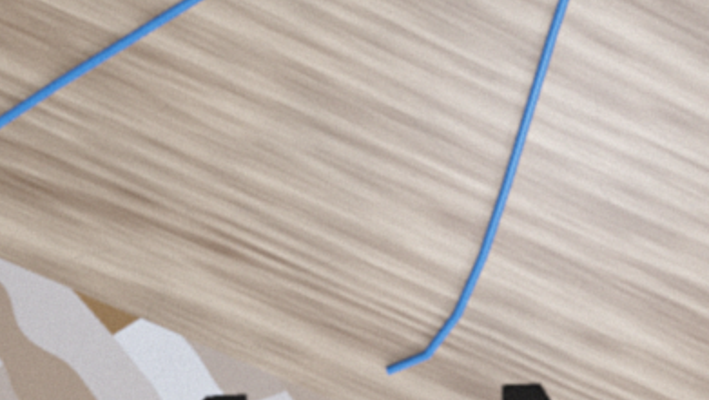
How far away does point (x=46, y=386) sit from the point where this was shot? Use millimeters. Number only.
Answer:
400
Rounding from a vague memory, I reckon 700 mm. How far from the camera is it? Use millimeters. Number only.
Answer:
400
